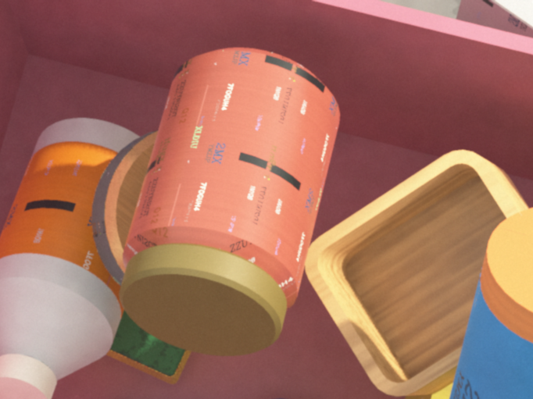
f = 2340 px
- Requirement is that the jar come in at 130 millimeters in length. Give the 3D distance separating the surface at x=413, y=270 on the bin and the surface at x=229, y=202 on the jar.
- 151 millimeters.
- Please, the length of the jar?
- 132 millimeters.
